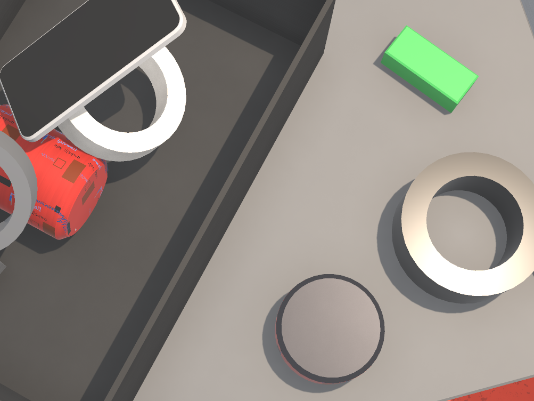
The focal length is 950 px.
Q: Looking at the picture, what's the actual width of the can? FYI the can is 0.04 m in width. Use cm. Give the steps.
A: Physical span = 4.0 cm (given)
No estimate is needed, so the answer is 4.0 cm.
